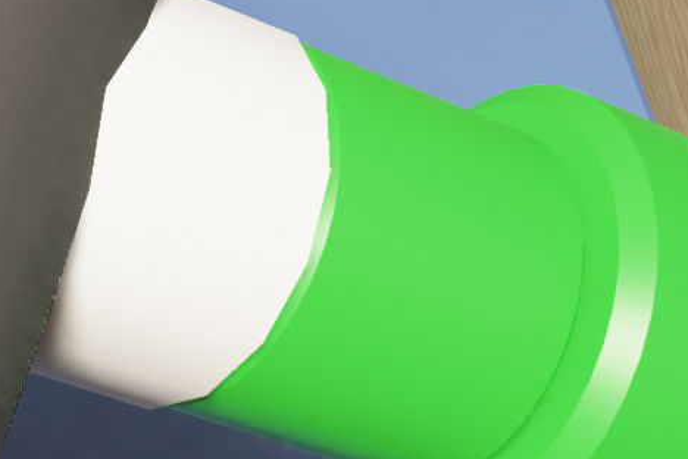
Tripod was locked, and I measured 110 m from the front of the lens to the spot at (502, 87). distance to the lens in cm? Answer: That 110 m doesn't fit this picture. I'd estimate 109.6 cm.
